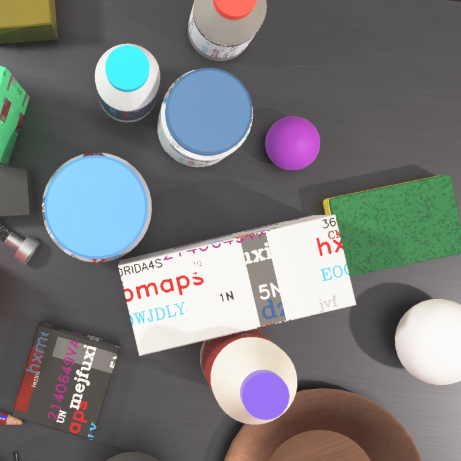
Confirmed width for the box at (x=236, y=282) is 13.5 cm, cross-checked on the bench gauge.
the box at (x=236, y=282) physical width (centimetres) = 13.5
